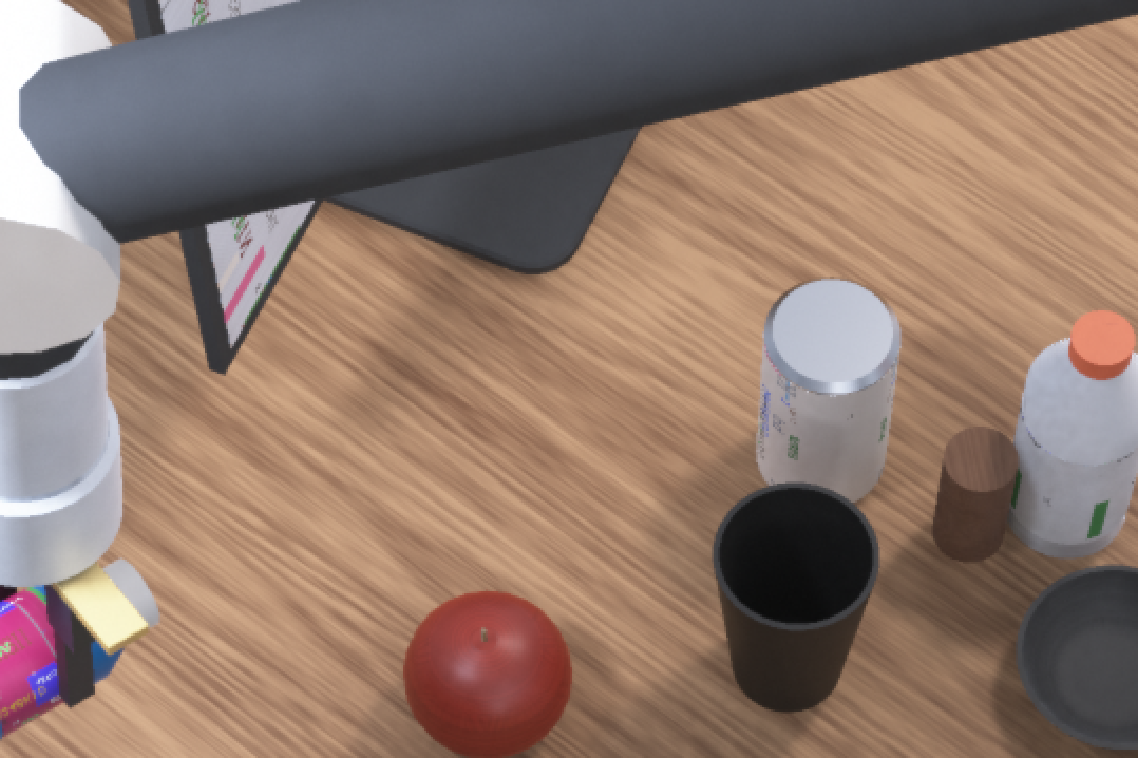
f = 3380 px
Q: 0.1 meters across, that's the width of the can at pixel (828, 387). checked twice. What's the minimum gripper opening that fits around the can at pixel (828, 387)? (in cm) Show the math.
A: True size = 10.0 cm (as stated)
Answer: 10.0 cm
